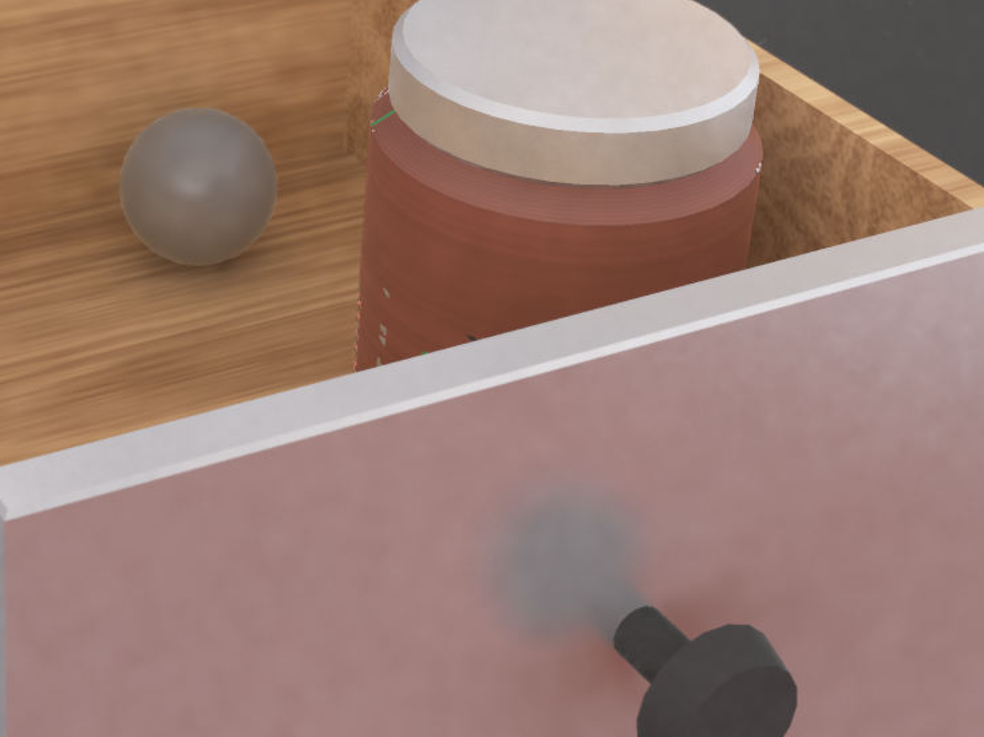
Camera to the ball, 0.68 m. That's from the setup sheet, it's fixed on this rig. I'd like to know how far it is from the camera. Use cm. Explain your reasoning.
Depth = 68.0 cm (as stated)
Answer: 68.0 cm
